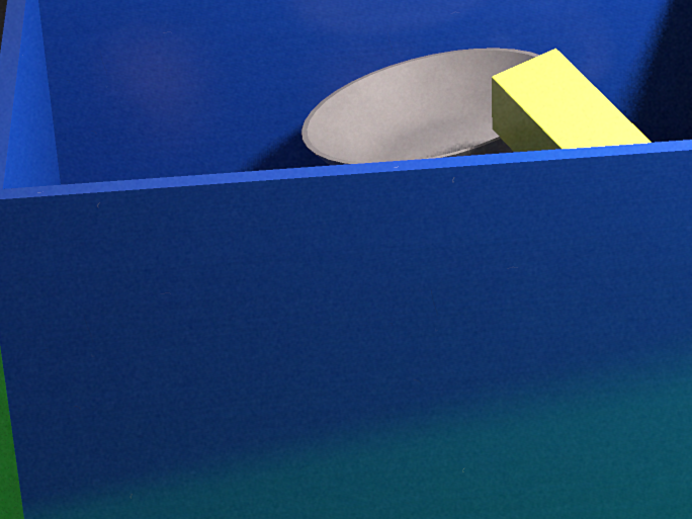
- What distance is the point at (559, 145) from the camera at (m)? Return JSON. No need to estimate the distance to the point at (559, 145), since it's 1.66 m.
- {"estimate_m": 1.66}
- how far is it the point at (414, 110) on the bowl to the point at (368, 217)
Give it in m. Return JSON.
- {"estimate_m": 0.33}
